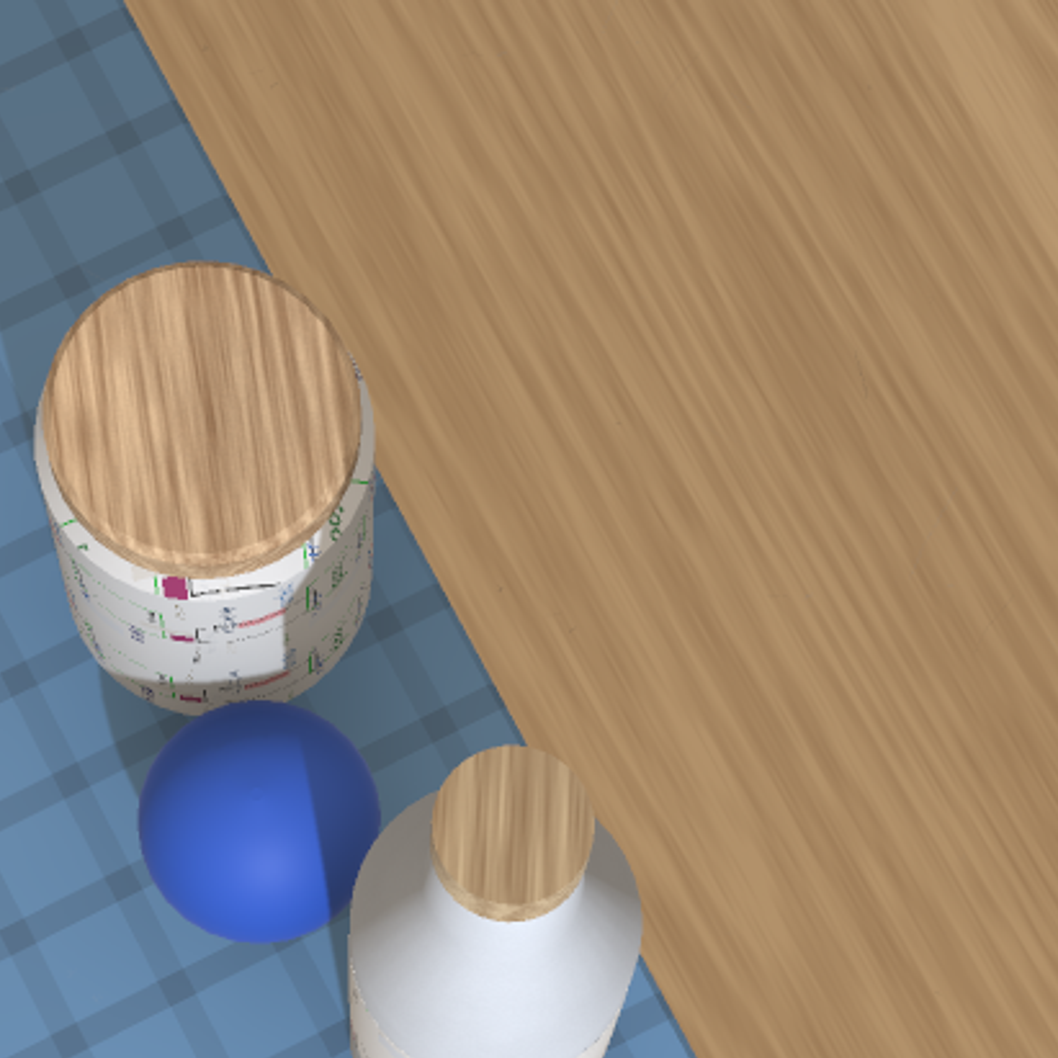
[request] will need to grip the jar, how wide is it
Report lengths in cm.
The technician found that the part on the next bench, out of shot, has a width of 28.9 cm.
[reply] 7.2 cm.
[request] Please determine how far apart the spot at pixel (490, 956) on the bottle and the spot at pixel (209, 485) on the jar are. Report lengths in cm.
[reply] 13.4 cm.
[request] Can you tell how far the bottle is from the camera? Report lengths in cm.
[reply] 83.1 cm.
